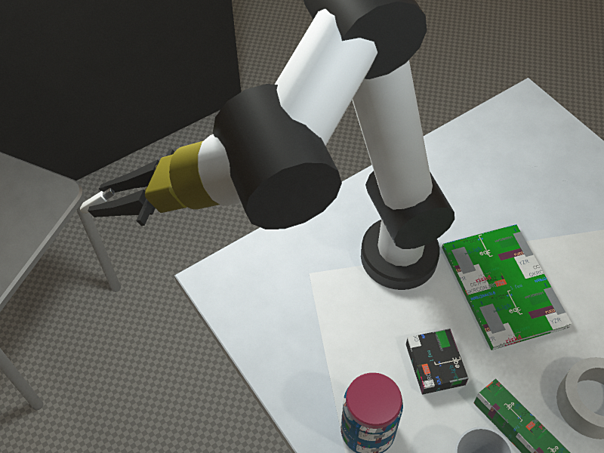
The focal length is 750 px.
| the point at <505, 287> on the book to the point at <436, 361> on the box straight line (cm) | 19 |
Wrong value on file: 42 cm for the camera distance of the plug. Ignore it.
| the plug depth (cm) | 88.9 |
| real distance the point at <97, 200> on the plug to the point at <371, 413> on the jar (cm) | 45.3 |
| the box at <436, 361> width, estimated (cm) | 7.5 |
